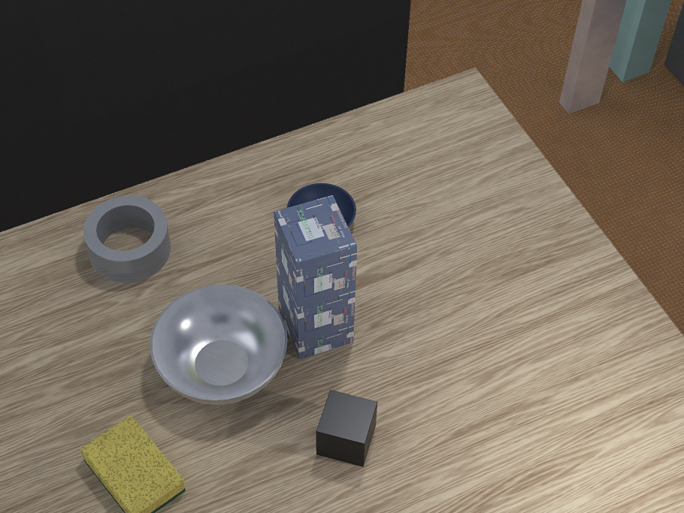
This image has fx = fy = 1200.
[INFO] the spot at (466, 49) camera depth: 3.21 m.
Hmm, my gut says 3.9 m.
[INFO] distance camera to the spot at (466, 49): 3.21 m.
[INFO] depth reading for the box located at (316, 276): 1.38 m.
